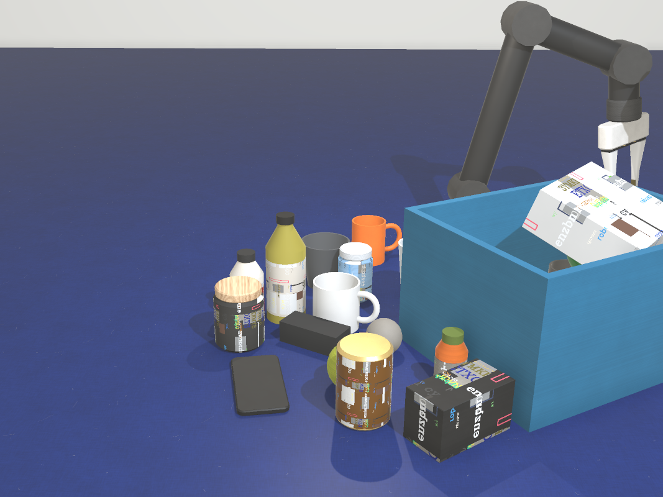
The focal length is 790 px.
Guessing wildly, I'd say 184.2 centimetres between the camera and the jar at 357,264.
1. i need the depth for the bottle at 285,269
128 centimetres.
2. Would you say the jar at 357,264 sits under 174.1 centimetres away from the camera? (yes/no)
yes
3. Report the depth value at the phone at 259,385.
Approximately 112.5 centimetres.
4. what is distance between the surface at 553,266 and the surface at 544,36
approx 45.9 centimetres
